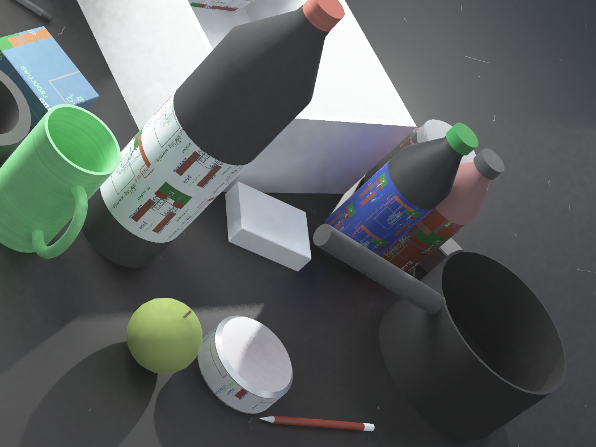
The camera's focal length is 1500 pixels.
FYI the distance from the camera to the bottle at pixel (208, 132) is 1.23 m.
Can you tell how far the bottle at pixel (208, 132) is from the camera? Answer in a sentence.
The depth of the bottle at pixel (208, 132) is 1.23 m.

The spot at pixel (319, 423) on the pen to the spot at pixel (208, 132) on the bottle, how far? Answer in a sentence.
The straight-line distance between the spot at pixel (319, 423) on the pen and the spot at pixel (208, 132) on the bottle is 0.31 m.

